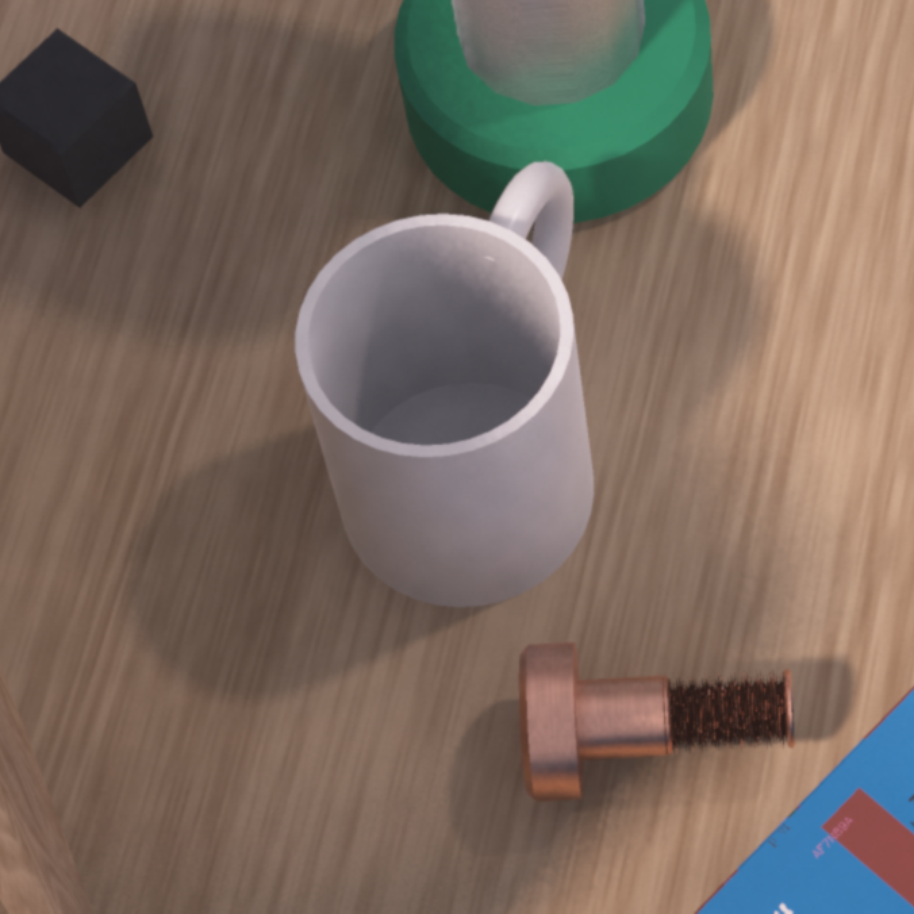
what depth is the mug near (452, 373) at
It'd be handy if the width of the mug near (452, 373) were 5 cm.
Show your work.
Real span ≈ 6.4 cm
Edges: (307, 398), (580, 379)
Apparent span = √((580 − 307)² + (398 − 379)²) = 274 px
Focal length ≈ 3250 px
Distance = focal length × real span ÷ apparent span = 3250 × 6.4 ÷ 274 = 75.9 cm
